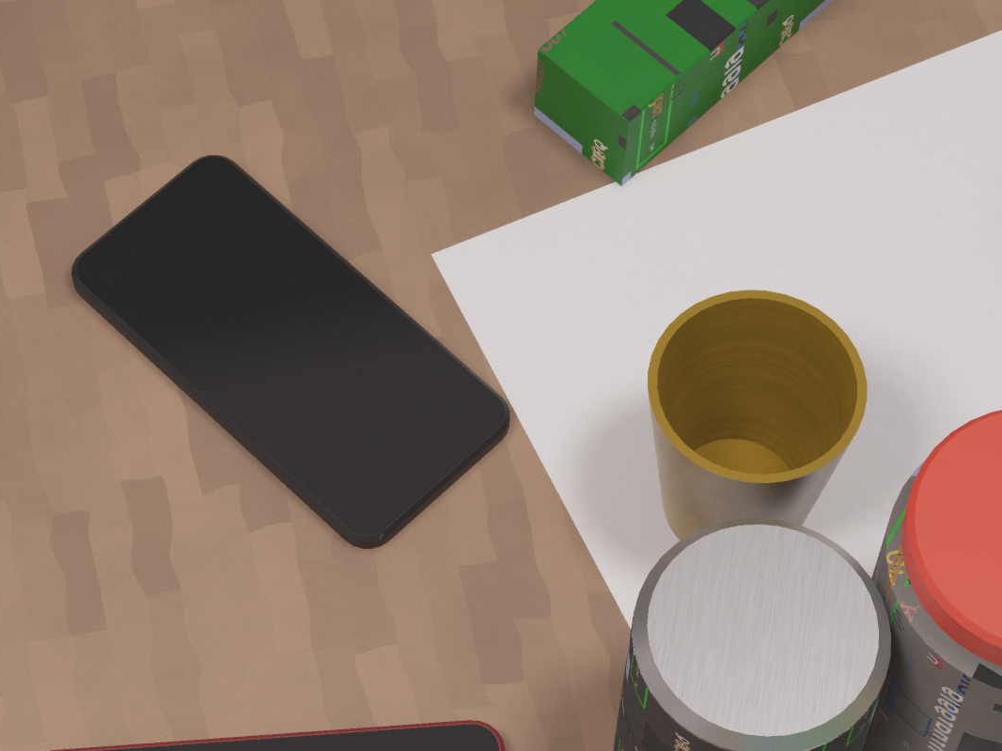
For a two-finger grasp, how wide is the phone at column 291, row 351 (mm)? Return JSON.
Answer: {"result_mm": 73}
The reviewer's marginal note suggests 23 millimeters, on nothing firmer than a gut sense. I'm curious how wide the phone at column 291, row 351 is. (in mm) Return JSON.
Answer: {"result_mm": 73}
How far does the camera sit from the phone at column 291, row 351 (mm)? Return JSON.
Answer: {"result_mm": 1075}
